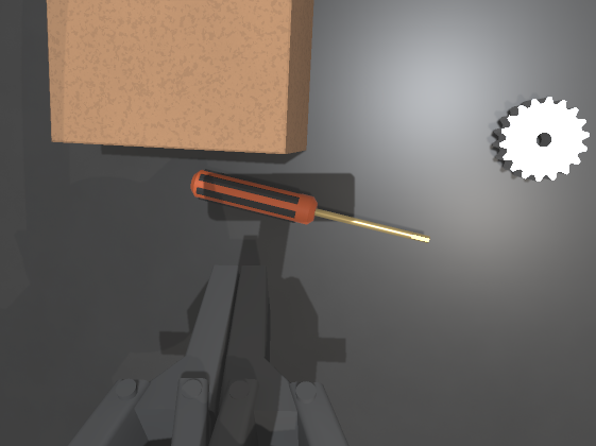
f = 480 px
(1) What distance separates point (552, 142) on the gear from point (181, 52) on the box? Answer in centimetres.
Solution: 18.5
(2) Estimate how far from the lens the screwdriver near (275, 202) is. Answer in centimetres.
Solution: 26.4
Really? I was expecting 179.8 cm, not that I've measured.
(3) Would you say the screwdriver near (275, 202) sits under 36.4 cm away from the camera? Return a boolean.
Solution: true
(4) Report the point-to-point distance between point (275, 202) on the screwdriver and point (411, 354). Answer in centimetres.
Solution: 12.2
